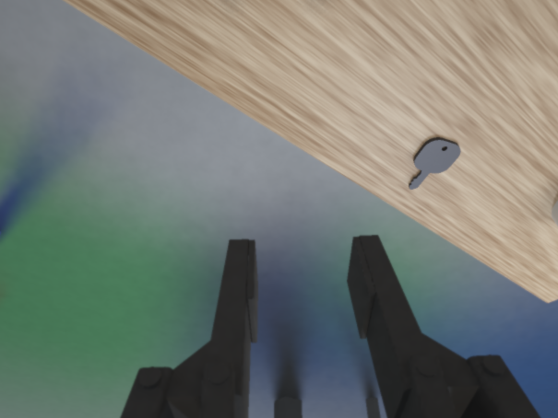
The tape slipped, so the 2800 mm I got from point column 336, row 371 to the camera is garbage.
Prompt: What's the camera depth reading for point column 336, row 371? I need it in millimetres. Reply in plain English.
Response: It's 2340 mm away.

